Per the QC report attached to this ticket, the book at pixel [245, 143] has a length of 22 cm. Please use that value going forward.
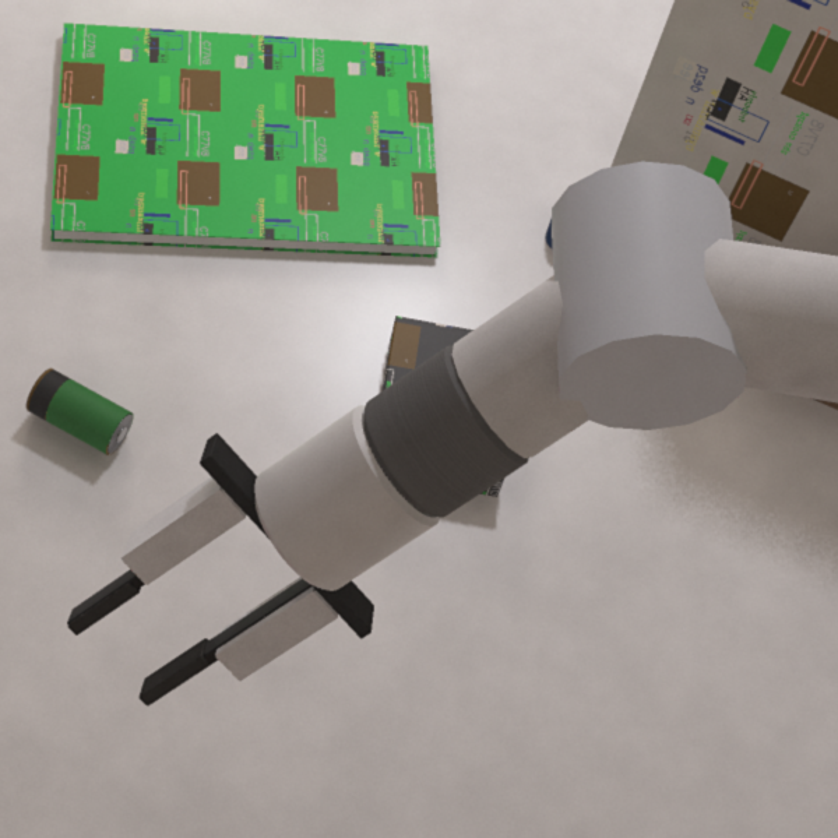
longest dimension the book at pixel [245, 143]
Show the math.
Actual size ≈ 22.0 cm (from the question)
So the length is 22.0 cm.
